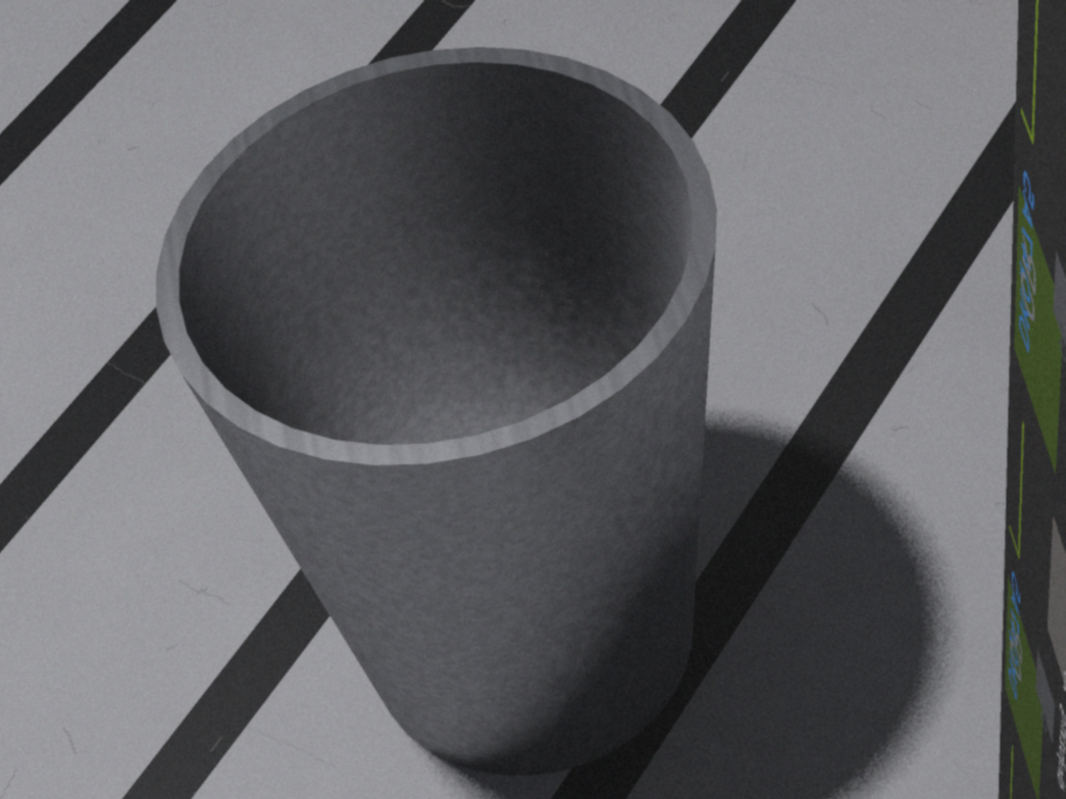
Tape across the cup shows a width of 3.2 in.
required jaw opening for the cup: 3.2 in
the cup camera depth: 16.4 in
